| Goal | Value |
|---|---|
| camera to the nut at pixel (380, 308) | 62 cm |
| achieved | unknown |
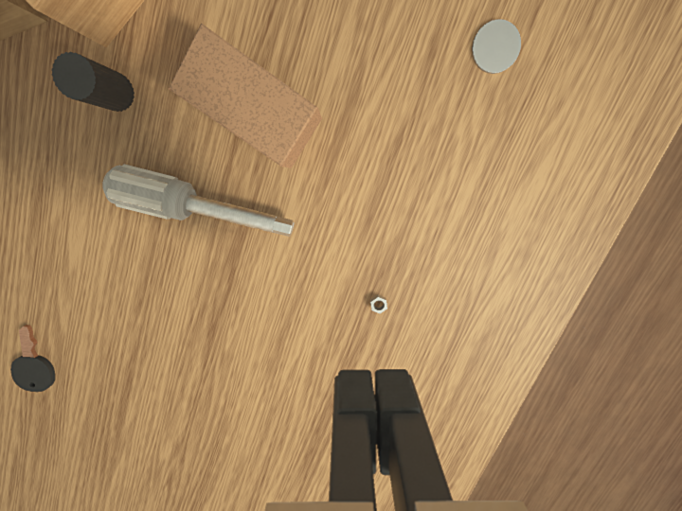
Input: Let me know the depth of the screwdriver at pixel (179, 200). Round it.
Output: 17 cm
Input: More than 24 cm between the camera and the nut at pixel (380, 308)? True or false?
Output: false
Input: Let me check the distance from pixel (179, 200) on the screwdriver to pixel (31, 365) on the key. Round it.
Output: 17 cm
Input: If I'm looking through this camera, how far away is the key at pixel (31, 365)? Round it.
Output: 22 cm
